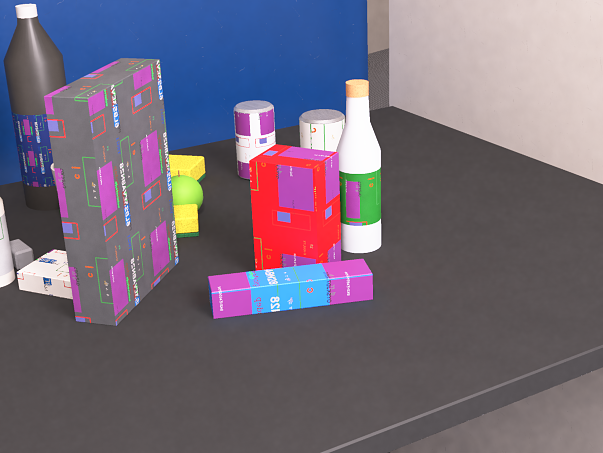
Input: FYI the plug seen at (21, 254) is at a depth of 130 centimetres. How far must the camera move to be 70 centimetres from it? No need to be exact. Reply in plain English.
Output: That would be 60 centimetres.
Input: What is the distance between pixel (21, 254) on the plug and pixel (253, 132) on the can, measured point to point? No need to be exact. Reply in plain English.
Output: 44 centimetres
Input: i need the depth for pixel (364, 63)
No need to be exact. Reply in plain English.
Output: The camera is 207 centimetres from pixel (364, 63).
